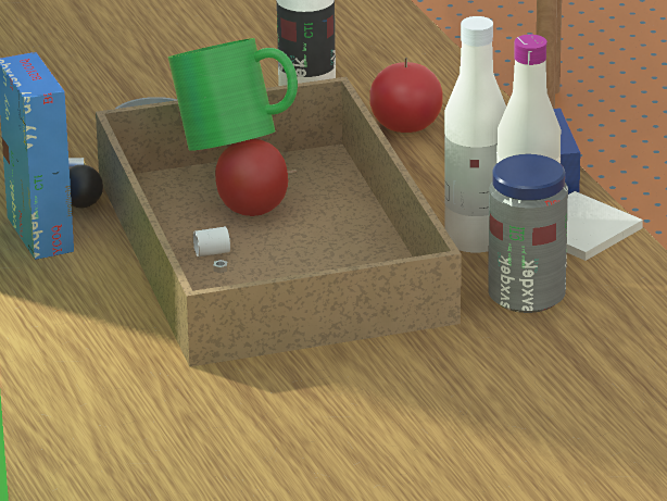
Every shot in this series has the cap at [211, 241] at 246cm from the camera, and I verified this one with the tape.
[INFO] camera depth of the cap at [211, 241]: 246cm
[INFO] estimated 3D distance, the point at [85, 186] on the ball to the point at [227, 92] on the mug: 13cm
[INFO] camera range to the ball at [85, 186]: 252cm
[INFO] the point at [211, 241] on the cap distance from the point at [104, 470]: 28cm
